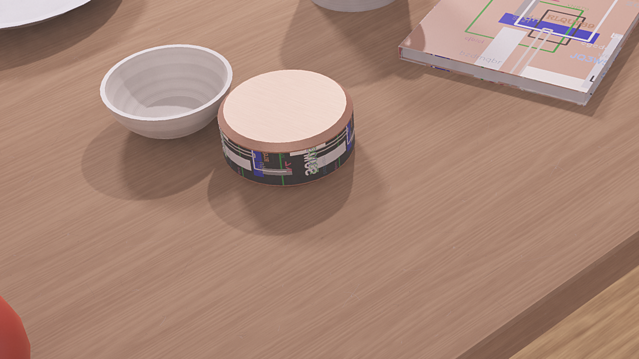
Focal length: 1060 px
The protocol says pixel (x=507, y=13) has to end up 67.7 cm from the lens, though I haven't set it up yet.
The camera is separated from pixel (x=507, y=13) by 76.7 cm.
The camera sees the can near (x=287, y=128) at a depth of 64 cm.
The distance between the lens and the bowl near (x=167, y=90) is 72.9 cm.
